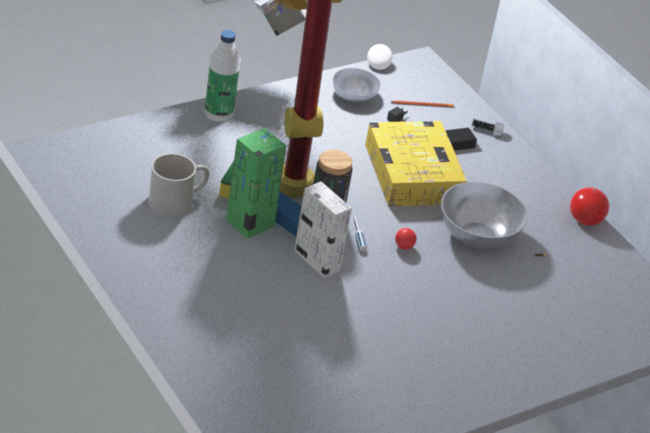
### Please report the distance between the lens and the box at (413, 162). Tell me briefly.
Around 349 cm.

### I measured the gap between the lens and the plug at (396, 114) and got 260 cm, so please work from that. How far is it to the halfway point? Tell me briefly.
Going by the figure you gave, it's 130 cm.

